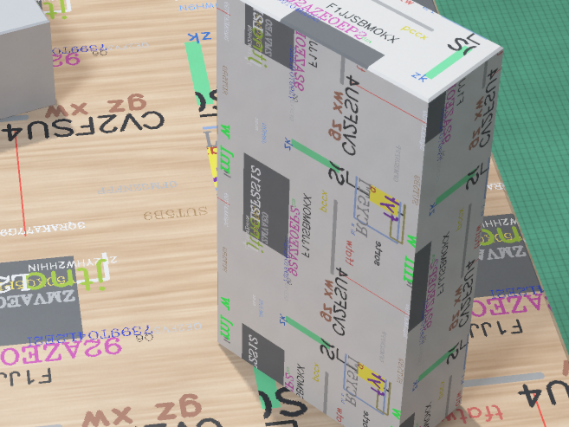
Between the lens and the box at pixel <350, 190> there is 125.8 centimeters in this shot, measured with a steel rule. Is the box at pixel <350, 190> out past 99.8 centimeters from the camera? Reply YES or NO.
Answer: YES
